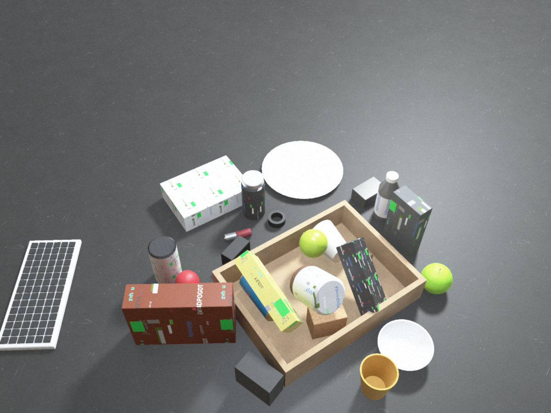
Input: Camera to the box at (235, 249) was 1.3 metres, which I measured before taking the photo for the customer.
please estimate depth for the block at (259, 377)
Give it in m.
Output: 1.07 metres
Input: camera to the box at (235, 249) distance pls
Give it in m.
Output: 1.3 metres
